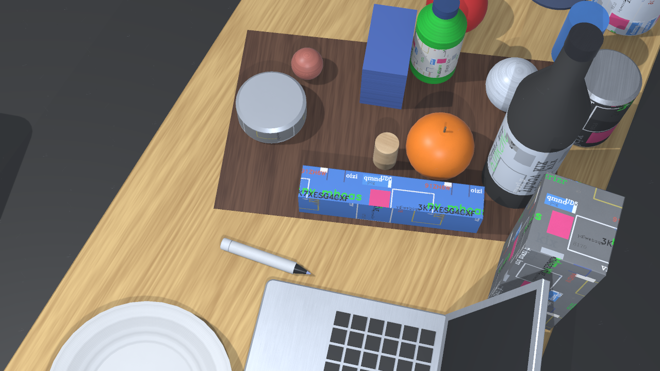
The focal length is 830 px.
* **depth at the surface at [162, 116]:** 209 cm
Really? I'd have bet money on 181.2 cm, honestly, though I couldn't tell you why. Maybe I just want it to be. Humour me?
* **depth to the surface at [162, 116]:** 209 cm
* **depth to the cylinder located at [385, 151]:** 95.9 cm
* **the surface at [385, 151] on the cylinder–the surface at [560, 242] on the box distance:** 27 cm
